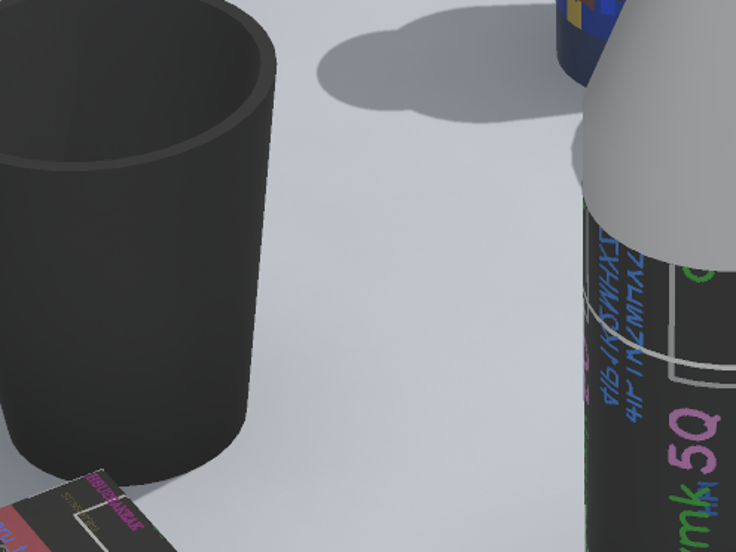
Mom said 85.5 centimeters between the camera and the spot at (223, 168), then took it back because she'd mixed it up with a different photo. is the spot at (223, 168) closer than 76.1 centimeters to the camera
yes

